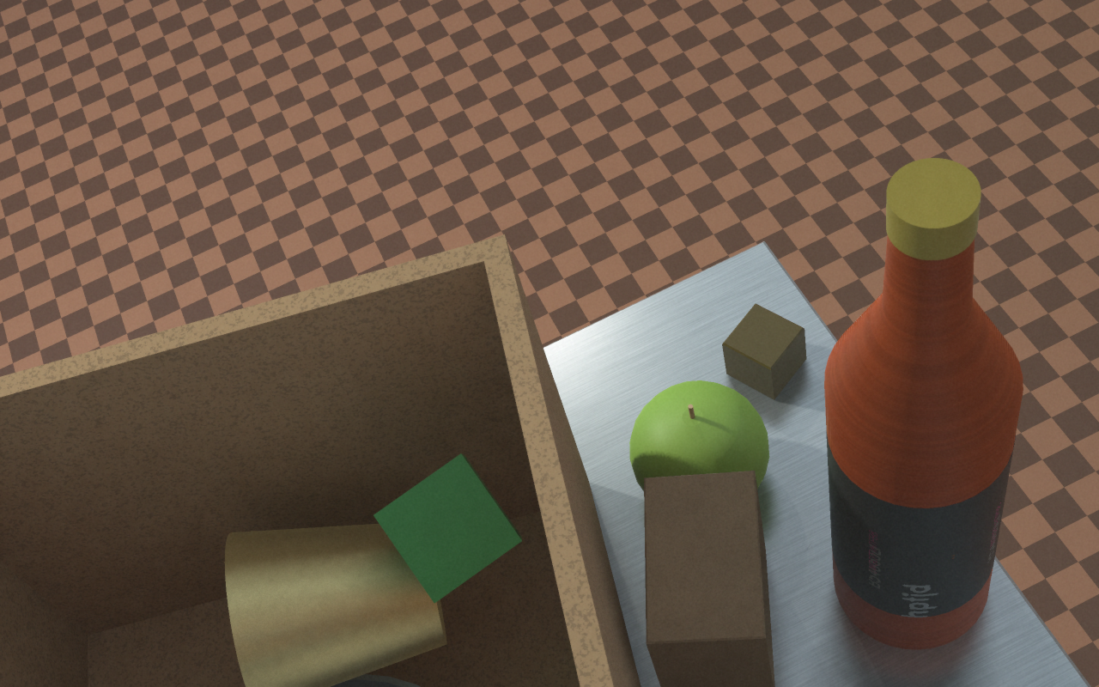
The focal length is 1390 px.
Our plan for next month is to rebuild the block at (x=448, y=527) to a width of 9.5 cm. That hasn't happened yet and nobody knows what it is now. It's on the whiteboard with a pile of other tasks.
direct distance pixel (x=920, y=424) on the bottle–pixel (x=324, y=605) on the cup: 27.7 cm
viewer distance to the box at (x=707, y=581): 62.3 cm
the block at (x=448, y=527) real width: 4.7 cm
